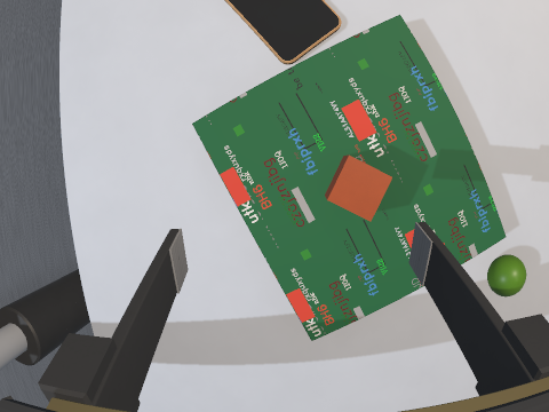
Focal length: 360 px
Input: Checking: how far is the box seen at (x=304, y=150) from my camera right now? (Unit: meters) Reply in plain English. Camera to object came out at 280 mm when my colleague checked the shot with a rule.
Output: The depth is 0.28m.
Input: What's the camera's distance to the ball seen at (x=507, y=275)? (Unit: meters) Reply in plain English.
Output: 0.269m from the camera.
